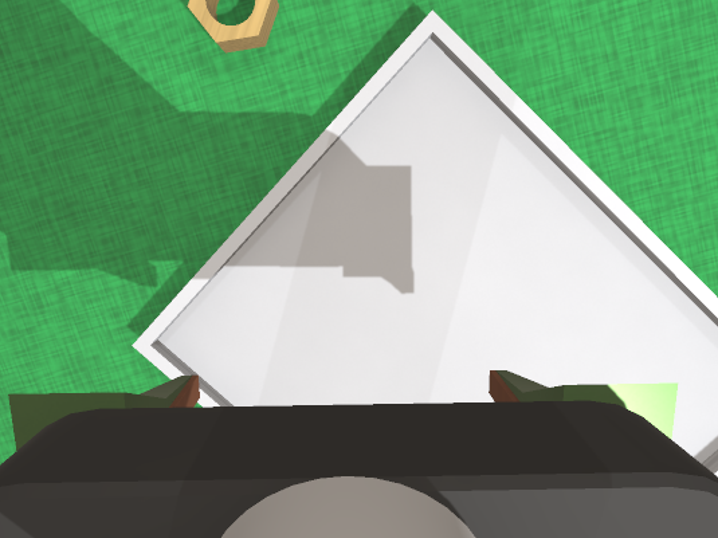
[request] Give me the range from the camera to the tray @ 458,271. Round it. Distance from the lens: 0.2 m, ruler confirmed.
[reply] The distance from the camera to the tray @ 458,271 is 0.2 m.
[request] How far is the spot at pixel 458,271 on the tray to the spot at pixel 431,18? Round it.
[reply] The spot at pixel 458,271 on the tray and the spot at pixel 431,18 are 0.09 m apart.
